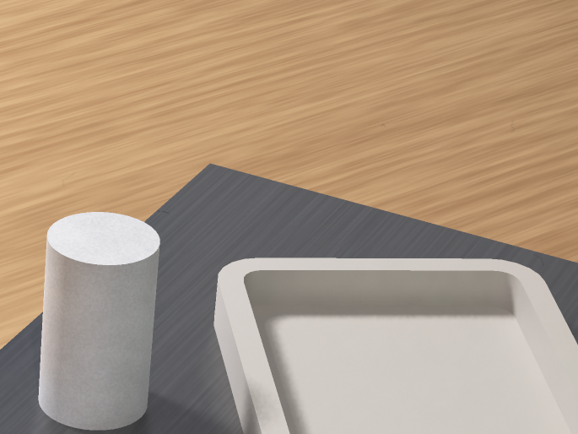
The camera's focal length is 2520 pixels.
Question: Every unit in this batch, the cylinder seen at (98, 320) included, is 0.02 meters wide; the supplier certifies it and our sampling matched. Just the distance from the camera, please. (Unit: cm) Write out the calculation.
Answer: Real size = 2.0 cm (as stated)
Edges: (43, 316), (153, 325)
Size in the image = √((153 - 43)² + (325 - 316)²) = 110 px
Distance = focal length · real size / size in the image = 2520 · 2.0 / 110 = 45.8 cm
